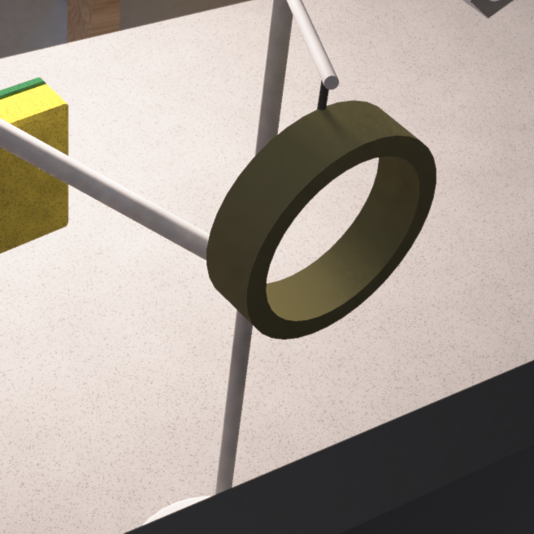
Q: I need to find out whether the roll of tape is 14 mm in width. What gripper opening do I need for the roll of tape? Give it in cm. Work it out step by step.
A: Depth ≈ 52.3 cm
Opposite edges: (234, 307), (407, 129)
Apparent size = √((407 − 234)² + (307 − 129)²) = 248 px
Focal length ≈ 1420 px
True size = depth × apparent size / focal length = 52.3 × 248 / 1420 = 9.1 cm
